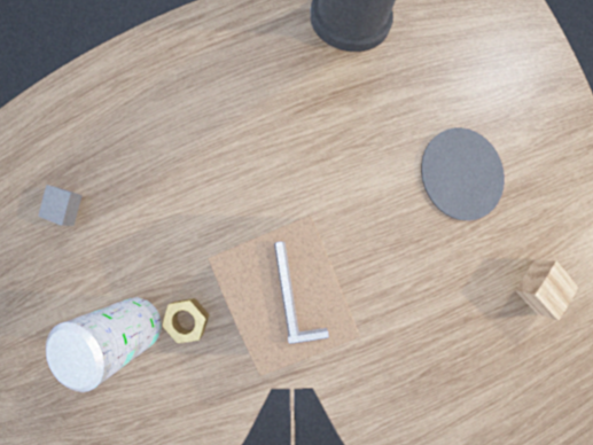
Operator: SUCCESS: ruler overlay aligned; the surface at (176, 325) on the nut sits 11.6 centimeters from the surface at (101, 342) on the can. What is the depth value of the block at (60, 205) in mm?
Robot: ~332mm.
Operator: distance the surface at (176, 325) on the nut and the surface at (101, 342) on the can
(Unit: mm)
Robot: 116mm.
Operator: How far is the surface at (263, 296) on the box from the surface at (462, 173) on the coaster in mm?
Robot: ~238mm.
